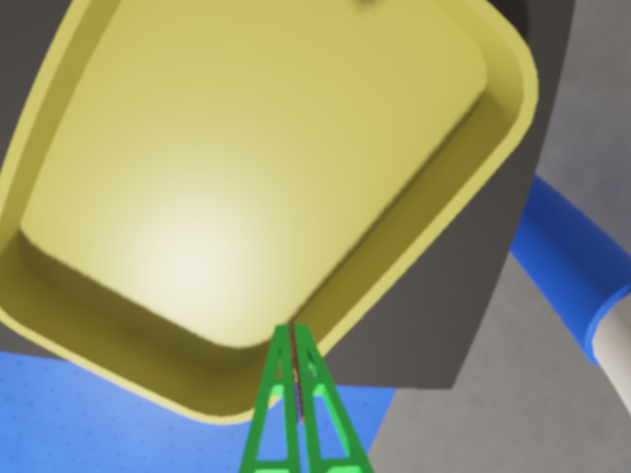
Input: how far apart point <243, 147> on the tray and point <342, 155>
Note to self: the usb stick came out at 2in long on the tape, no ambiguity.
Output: 2.2in
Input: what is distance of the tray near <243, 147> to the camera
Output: It's roughly 10.3in from the lens.
